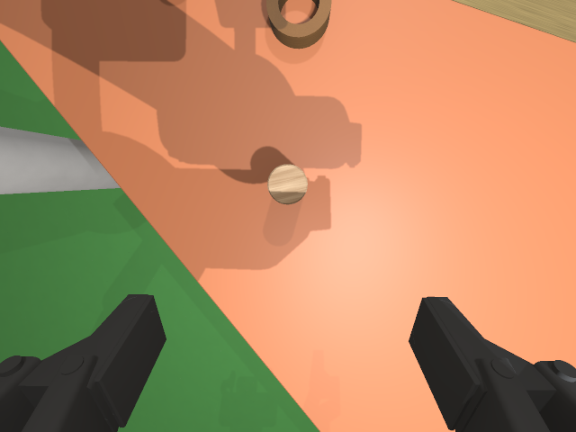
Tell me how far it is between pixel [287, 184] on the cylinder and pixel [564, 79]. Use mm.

They're about 247 mm apart.

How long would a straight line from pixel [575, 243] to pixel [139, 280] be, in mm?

Roughly 1327 mm in a straight line.

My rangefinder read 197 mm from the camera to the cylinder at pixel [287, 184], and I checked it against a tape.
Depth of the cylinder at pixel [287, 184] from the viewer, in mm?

I'll go with the given 197 mm.

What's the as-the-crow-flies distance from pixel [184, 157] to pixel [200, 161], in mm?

It comes to 17 mm.

